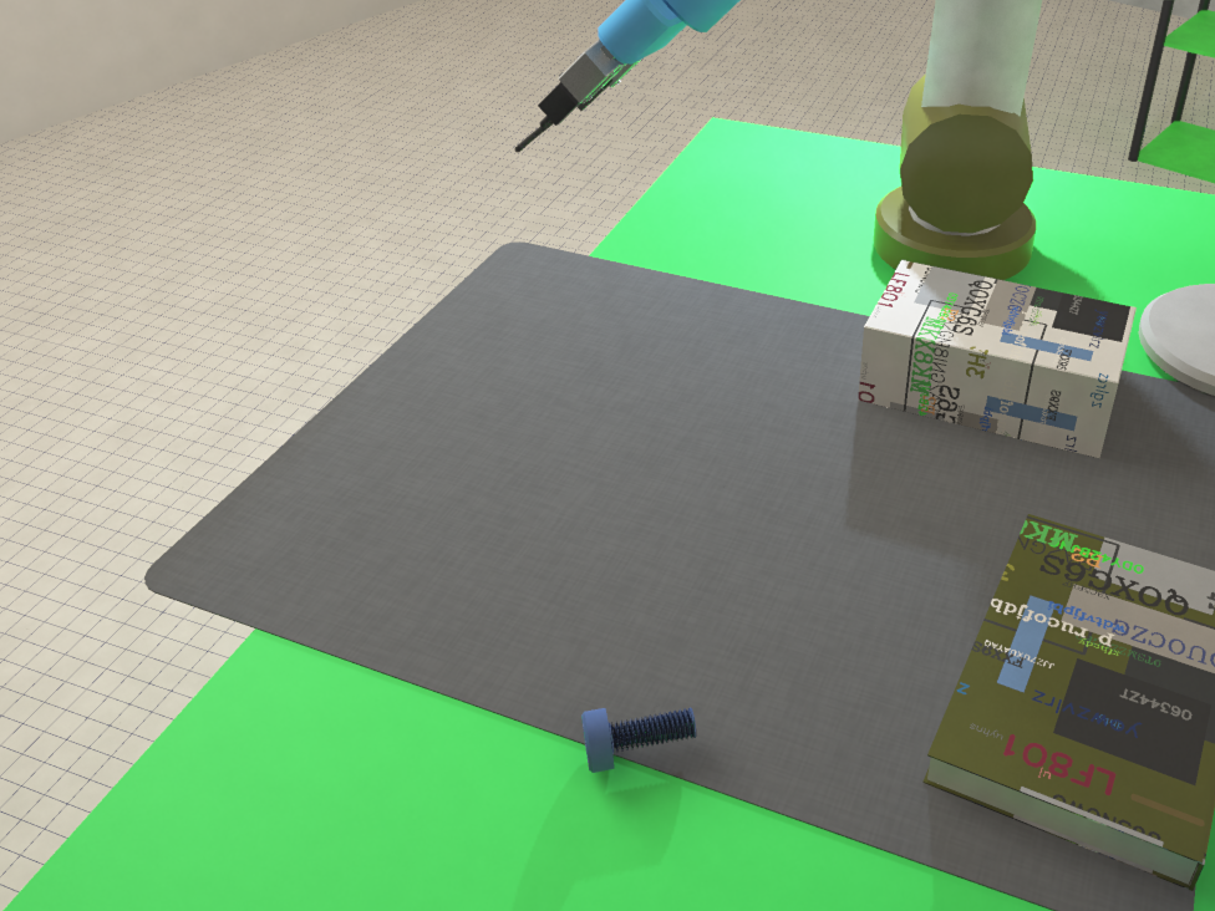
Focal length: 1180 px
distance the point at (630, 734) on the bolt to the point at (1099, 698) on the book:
9.6 inches
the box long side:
6.7 inches
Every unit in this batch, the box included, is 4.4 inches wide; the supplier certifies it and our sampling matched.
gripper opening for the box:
4.4 inches
